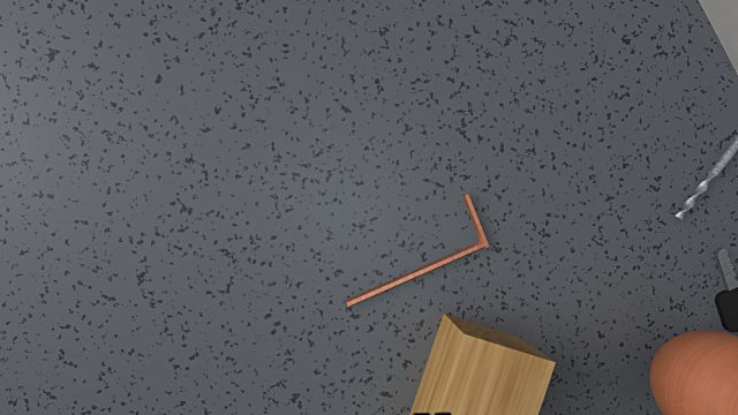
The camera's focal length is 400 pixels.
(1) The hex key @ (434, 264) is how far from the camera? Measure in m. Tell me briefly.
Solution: The distance from the camera to the hex key @ (434, 264) is 0.209m.
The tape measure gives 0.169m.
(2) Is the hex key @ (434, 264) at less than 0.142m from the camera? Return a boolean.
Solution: False
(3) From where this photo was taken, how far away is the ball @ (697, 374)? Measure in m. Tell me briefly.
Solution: Relative to the camera, the ball @ (697, 374) sits at a depth of 0.151m.
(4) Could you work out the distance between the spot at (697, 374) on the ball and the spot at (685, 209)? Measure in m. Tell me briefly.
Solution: The spot at (697, 374) on the ball and the spot at (685, 209) are 0.07m apart.
